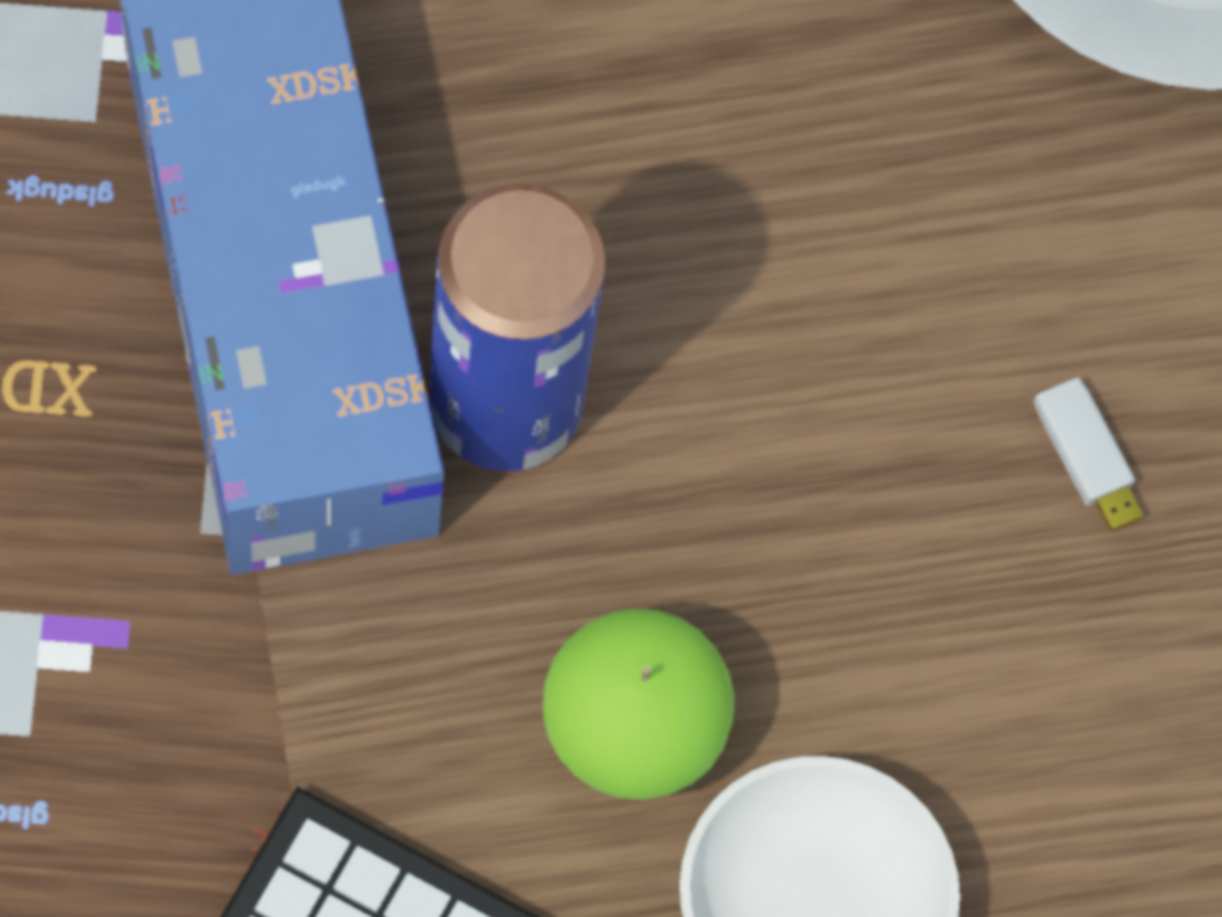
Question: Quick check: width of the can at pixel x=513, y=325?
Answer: Around 0.05 m

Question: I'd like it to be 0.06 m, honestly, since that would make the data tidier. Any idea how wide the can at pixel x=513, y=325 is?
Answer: Around 0.05 m

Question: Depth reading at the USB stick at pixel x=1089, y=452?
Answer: Around 1.51 m

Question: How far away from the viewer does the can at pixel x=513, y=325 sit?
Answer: Around 1.39 m

